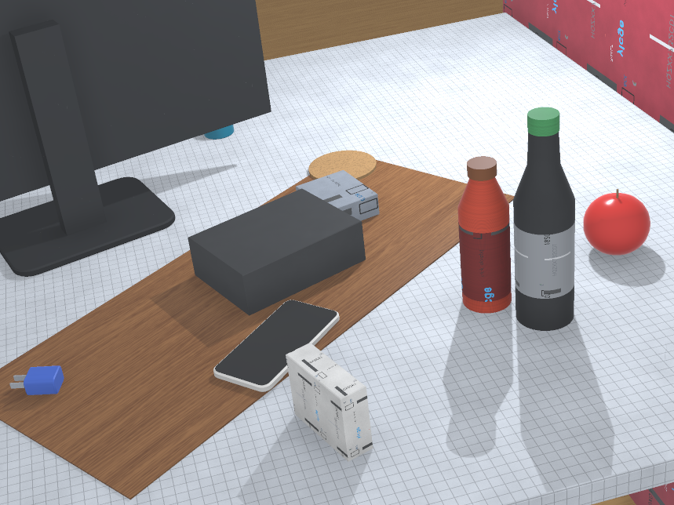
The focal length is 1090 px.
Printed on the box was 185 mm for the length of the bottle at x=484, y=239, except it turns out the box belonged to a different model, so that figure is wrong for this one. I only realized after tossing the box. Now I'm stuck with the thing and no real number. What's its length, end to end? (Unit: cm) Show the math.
Depth ≈ 113.2 cm
Opposite edges: (480, 156), (488, 313)
Size in pixels = sqrt((488 - 480)^2 + (313 - 156)^2) = 157 px
True size = depth * size in pixels / focal length = 113.2 * 157 / 1090 = 16.3 cm
